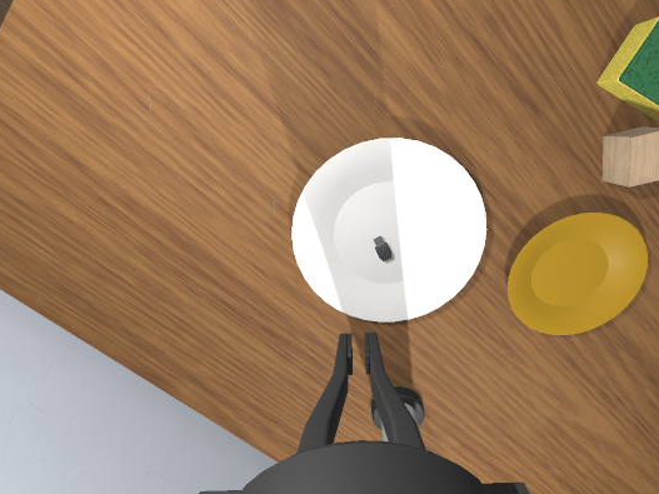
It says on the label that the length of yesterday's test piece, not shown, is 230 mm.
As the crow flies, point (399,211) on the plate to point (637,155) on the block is 275 mm.
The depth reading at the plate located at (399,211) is 419 mm.
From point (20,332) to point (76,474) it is 217 mm.
